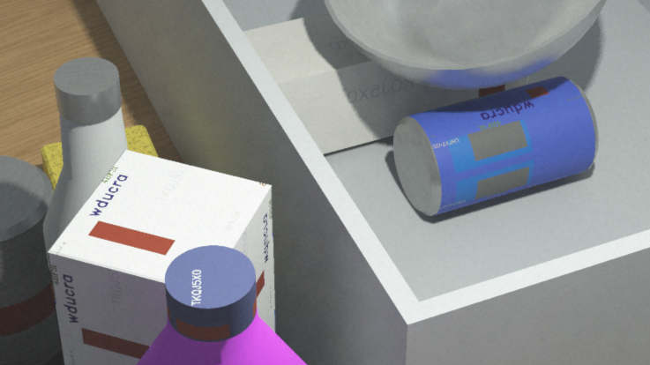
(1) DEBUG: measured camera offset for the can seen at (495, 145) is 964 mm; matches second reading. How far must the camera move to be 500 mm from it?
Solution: 464 mm
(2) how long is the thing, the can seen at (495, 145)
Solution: 133 mm
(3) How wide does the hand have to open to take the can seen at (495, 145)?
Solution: 64 mm
